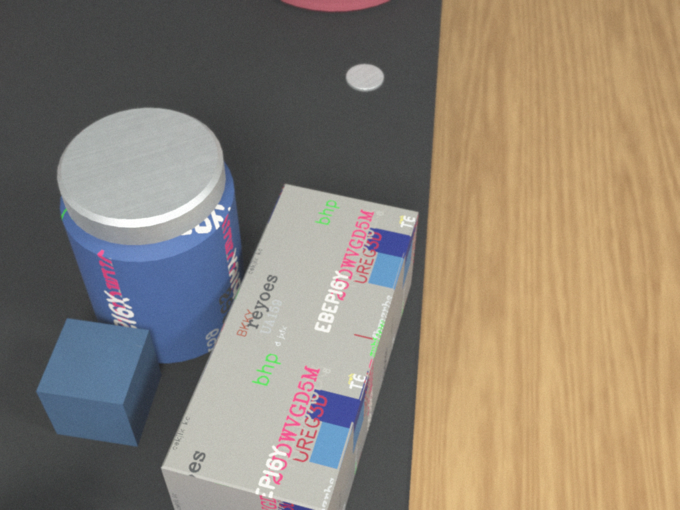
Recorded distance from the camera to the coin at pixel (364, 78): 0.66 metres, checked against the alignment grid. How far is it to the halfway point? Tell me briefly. It works out to 0.33 metres.
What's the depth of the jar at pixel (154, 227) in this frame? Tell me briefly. The distance from the camera to the jar at pixel (154, 227) is 0.427 metres.
